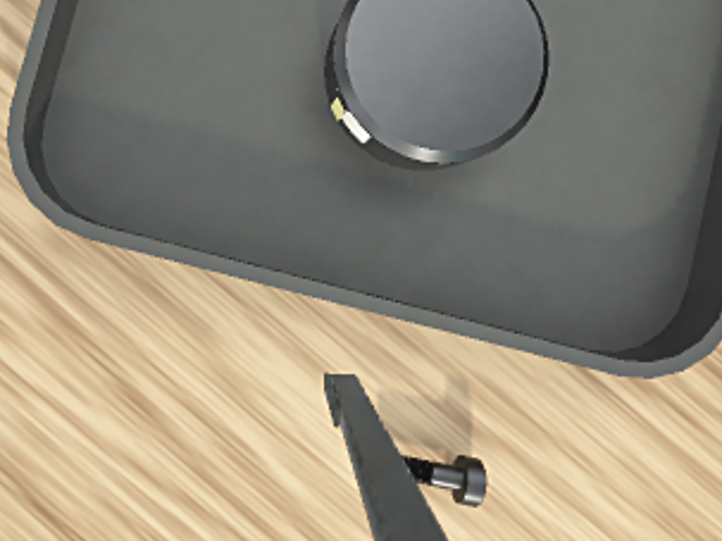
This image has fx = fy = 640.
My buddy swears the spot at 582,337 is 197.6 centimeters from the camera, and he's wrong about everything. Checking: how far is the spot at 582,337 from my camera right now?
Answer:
30 centimeters
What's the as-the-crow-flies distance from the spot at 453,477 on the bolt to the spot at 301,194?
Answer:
13.1 centimeters
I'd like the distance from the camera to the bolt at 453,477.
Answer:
28 centimeters
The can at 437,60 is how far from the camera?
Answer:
24.6 centimeters
